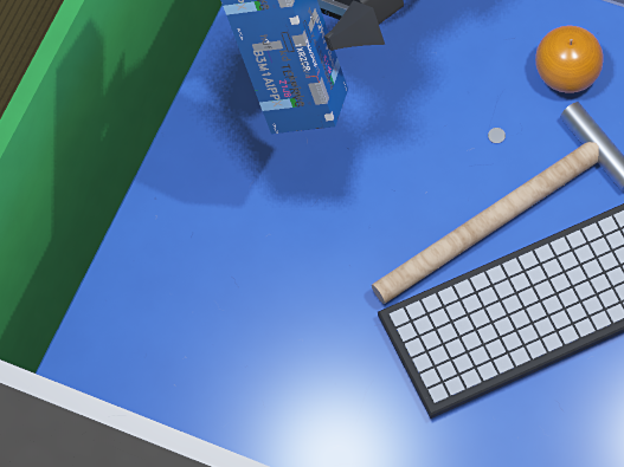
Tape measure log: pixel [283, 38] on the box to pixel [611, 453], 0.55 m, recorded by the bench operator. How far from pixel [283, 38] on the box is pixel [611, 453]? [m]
0.55 m.
